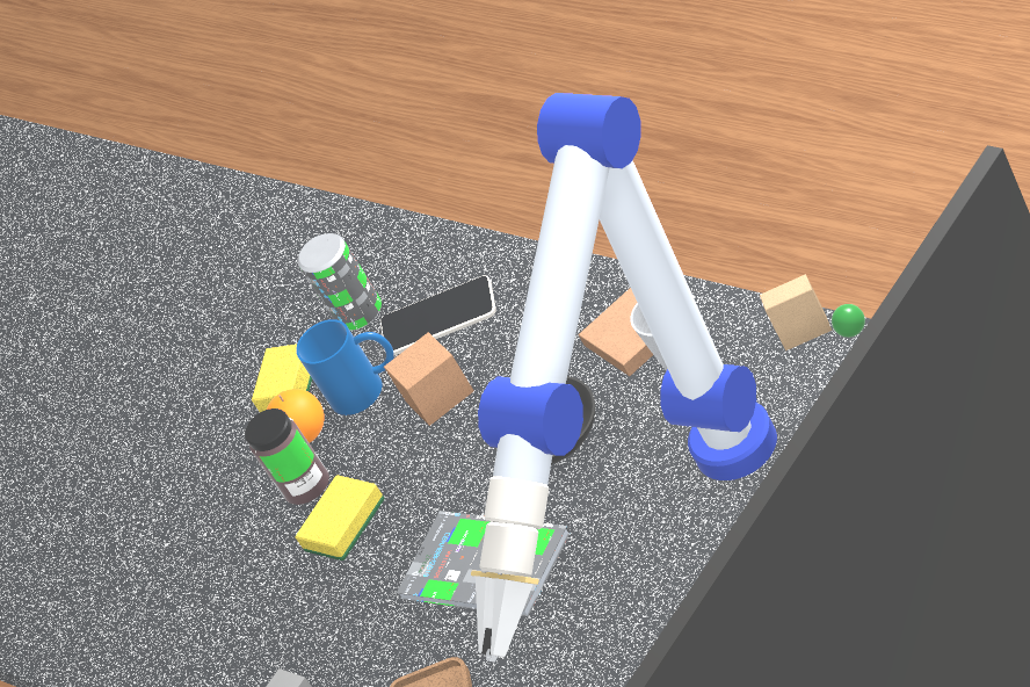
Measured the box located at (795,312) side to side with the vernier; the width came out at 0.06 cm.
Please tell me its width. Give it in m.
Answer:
Roughly 0.06 metres. The 0.06 cm figure must have the wrong number or unit.
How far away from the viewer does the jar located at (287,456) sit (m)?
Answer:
4.12 metres
